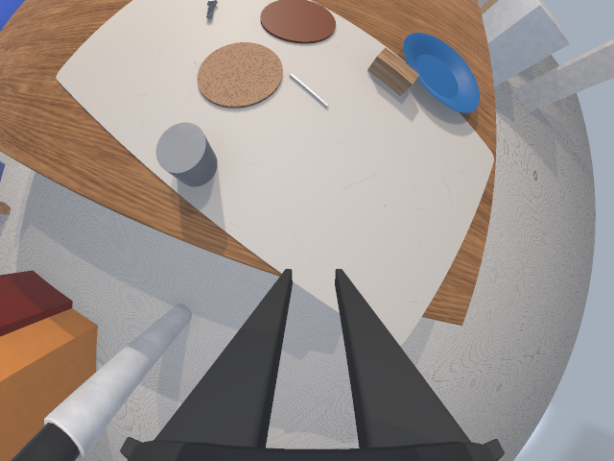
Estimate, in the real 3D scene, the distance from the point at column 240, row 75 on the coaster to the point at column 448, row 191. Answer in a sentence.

It comes to 10.9 inches.

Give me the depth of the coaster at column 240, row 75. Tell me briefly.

8.6 inches or so.

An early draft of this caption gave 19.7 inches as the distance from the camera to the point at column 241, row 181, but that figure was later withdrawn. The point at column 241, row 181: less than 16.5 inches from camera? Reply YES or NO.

YES.

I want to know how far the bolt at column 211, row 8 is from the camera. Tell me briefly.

Depth: 8.1 inches.

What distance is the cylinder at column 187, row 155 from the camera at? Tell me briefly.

Maybe 6.4 inches.

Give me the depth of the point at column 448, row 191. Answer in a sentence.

The point at column 448, row 191 sits about 10.4 inches away.

